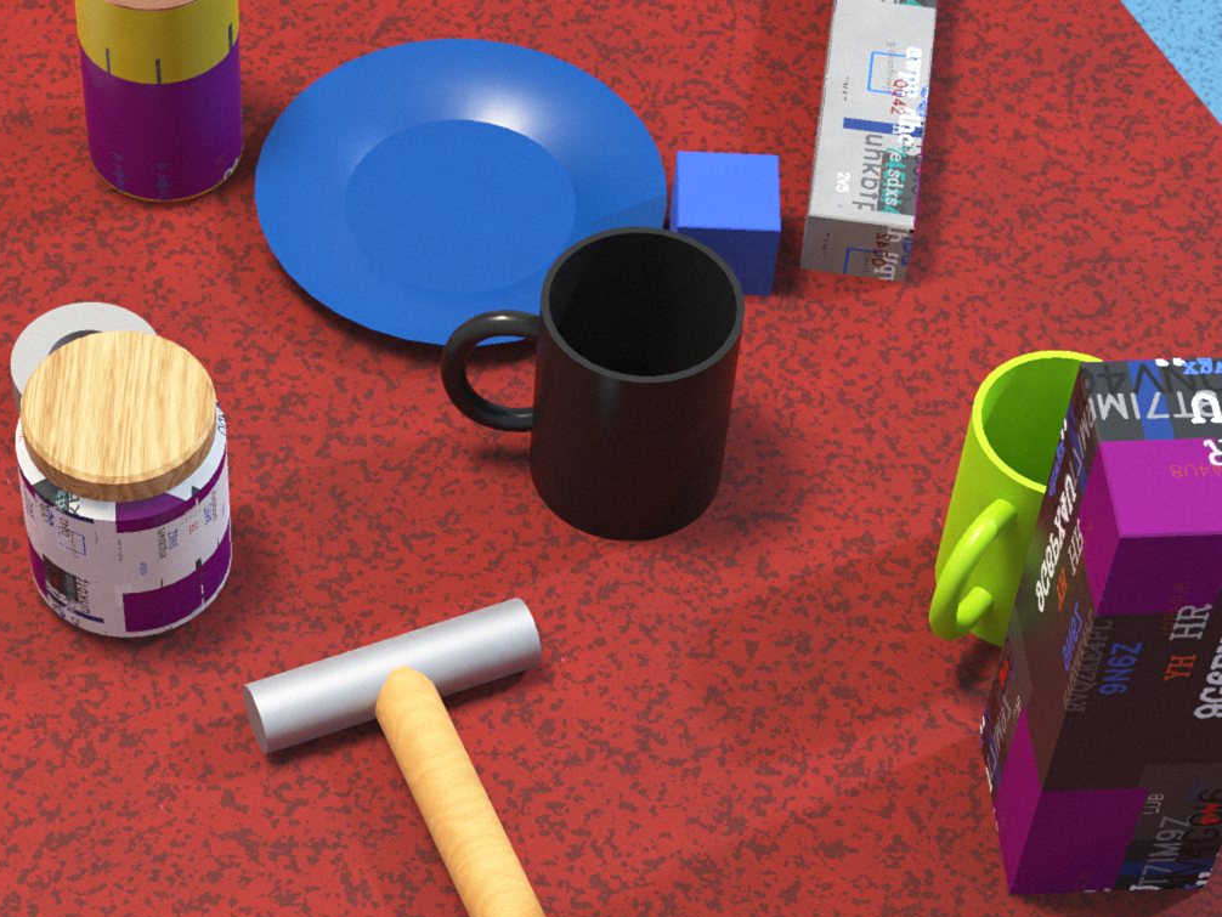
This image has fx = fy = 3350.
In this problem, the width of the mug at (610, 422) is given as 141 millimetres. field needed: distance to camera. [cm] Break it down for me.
Physical size ~ 14.1 cm (your figure)
Opposite edges: (529, 467), (735, 276)
Apparent size = sqrt((735 - 529)**2 + (467 - 276)**2) = 281 px
Distance = focal length * physical size / apparent size = 3350 * 14.1 / 281 = 168.1 cm
